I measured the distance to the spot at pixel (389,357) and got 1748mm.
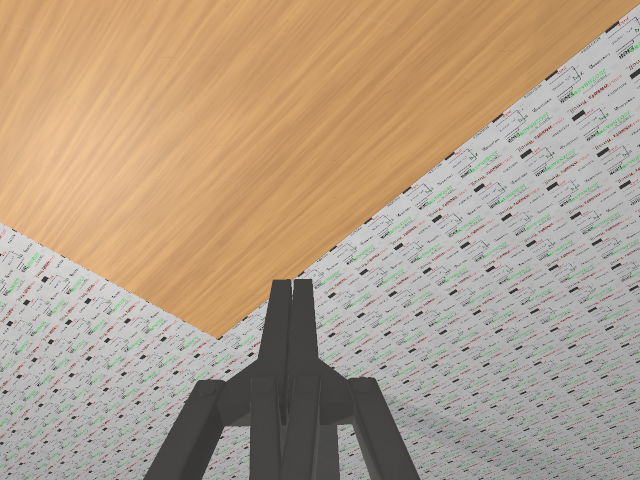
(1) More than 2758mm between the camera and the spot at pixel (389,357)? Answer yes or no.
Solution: No.
